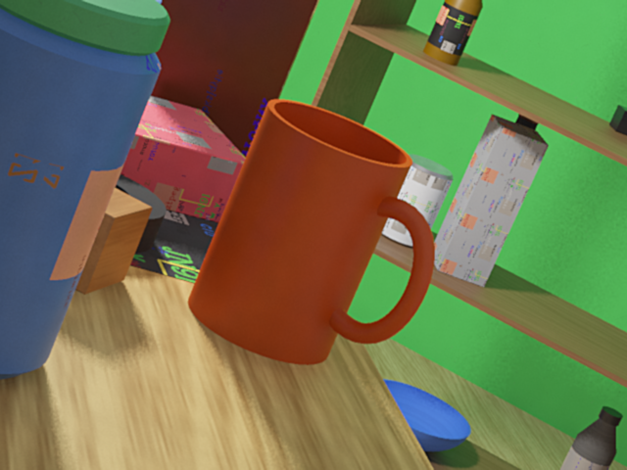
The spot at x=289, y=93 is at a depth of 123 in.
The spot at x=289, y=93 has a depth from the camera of 123 in.
